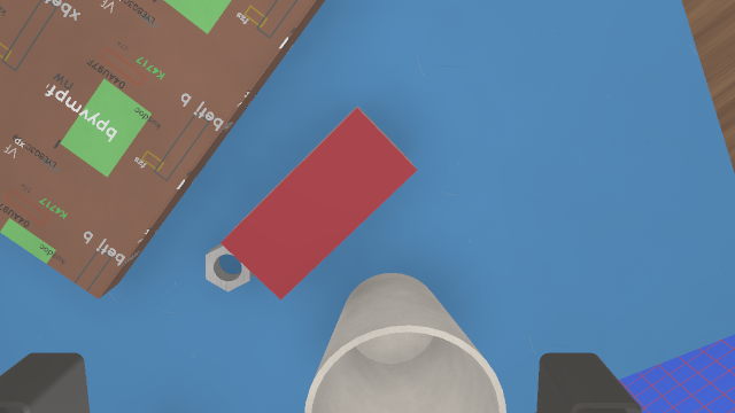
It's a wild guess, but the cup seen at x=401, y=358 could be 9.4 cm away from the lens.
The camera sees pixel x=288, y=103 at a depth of 33.3 cm.
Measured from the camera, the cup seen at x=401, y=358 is 36 cm away.
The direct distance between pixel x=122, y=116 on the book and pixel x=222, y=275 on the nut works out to 10.6 cm.
